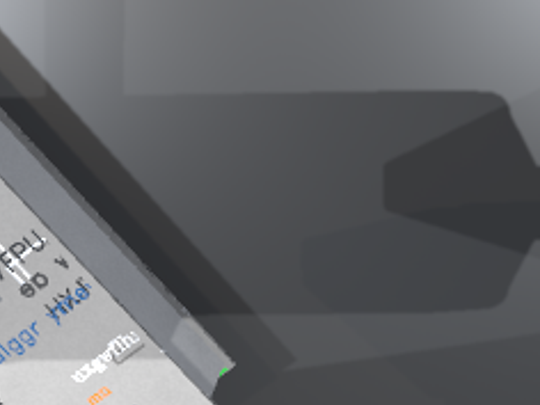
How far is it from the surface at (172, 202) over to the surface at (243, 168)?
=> About 1.7 cm.
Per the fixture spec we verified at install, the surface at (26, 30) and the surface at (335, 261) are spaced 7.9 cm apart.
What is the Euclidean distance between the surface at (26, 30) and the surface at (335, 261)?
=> According to the information above, 7.9 cm.
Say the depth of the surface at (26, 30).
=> That's 18.8 cm.
